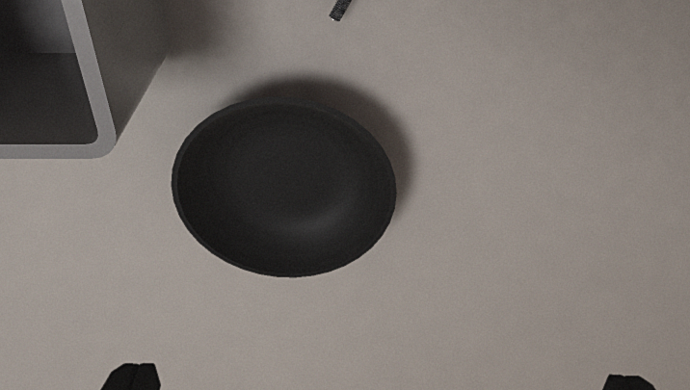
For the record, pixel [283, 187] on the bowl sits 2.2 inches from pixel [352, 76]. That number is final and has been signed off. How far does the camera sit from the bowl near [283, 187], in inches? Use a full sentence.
Measured from the camera, the bowl near [283, 187] is 9.8 inches away.

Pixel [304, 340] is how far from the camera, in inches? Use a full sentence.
Along the camera's viewing axis, pixel [304, 340] is 12.3 inches out.

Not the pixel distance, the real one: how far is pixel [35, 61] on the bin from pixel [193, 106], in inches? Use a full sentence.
The distance from pixel [35, 61] on the bin to pixel [193, 106] is 2.2 inches.

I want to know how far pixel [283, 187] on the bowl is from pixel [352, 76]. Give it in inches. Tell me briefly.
Straight-line distance, pixel [283, 187] on the bowl to pixel [352, 76]: 2.2 inches.

